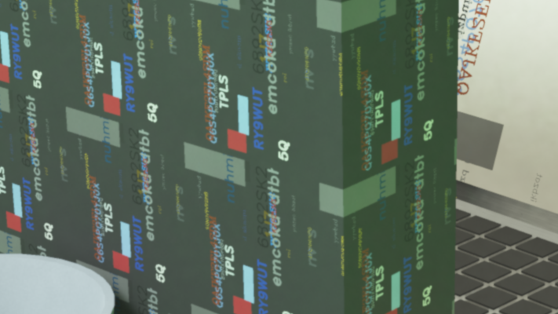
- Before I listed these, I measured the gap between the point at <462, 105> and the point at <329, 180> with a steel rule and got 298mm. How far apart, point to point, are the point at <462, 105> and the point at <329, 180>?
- 298mm
